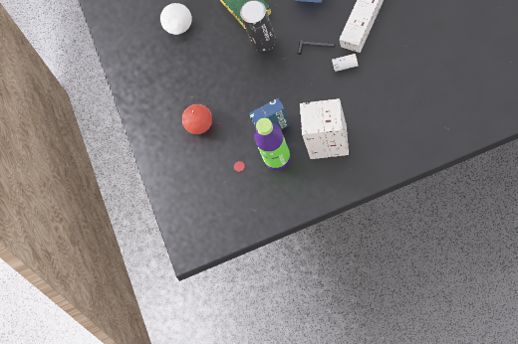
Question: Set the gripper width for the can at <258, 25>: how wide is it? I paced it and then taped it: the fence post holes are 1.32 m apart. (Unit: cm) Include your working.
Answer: Depth ≈ 238.7 cm
Endpoints: (246, 29), (270, 22)
Apparent size = √((270 - 246)² + (29 - 22)²) = 25 px
Focal length ≈ 1170 px
Real size = depth · apparent size / focal length = 238.7 · 25 / 1170 = 5.1 cm
